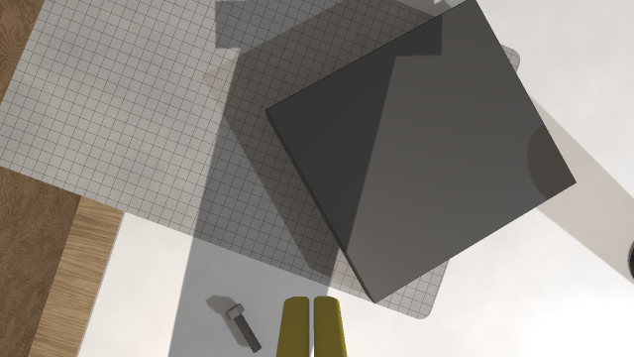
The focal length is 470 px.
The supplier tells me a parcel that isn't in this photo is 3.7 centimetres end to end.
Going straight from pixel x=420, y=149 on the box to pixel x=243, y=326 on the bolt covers 18.8 centimetres.
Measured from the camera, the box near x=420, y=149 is 34.7 centimetres away.
